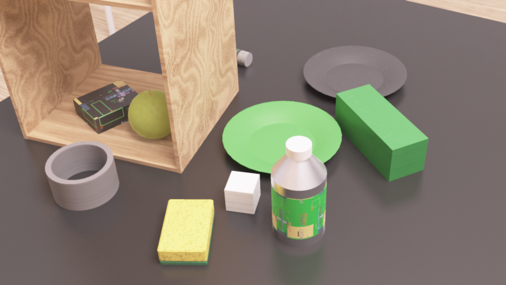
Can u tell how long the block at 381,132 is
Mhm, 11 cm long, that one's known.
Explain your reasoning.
Physical size = 11.0 cm, as given
There's nothing to calculate: the length is 11.0 cm.
